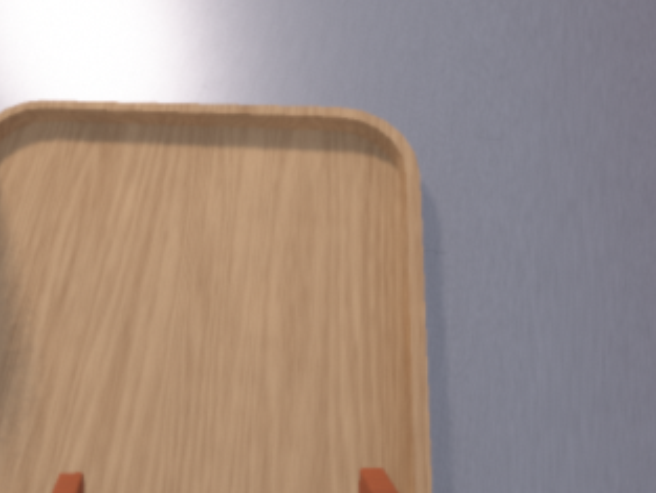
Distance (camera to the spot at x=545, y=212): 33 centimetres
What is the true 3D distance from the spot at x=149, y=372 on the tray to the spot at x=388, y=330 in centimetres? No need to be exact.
Roughly 12 centimetres.
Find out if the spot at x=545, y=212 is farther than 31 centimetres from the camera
Yes.
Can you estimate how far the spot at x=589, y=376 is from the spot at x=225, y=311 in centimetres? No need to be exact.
Roughly 18 centimetres.
